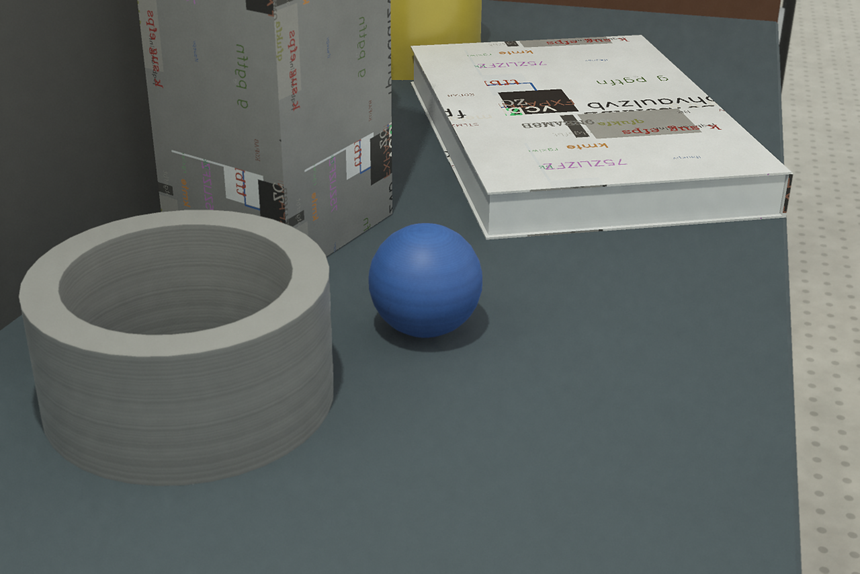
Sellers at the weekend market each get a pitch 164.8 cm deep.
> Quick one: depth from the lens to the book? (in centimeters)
56.8
